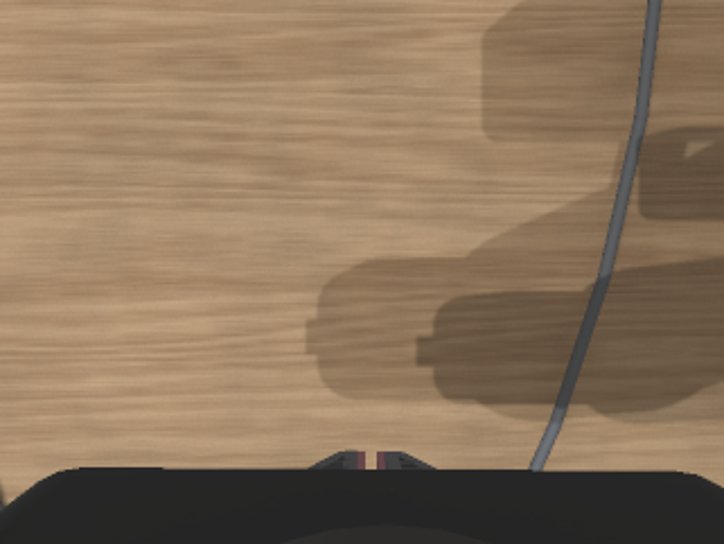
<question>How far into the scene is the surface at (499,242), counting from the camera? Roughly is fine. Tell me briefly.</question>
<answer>Estimated at 25 centimeters.</answer>
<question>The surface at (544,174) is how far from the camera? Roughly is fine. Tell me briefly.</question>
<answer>Maybe 25 centimeters.</answer>
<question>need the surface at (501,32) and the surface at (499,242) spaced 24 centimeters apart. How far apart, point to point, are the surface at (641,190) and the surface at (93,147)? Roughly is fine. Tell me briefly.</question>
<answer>Roughly 21 centimeters.</answer>
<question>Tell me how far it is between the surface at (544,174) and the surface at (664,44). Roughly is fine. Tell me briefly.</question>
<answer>Straight line: 7 centimeters.</answer>
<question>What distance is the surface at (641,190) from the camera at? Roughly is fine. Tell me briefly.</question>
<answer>25 centimeters, roughly.</answer>
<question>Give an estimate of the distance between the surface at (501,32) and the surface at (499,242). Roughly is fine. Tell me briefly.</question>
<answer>Just about 8 centimeters.</answer>
